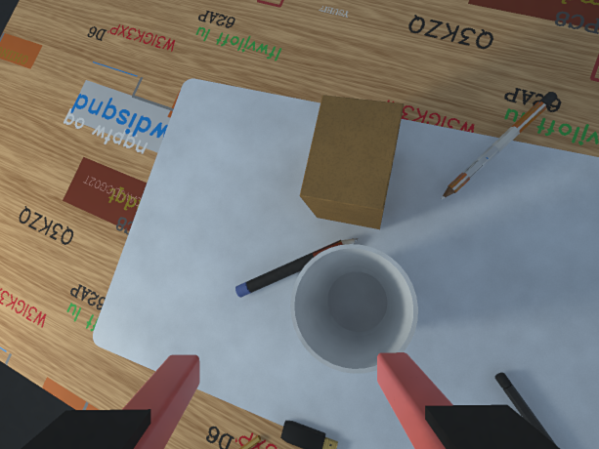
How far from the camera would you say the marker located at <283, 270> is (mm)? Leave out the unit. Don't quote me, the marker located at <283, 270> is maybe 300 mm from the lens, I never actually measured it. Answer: 355
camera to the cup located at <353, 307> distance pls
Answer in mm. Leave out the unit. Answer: 345
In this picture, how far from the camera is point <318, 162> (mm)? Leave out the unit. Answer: 279
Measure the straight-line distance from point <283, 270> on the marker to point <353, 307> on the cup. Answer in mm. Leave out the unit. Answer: 74
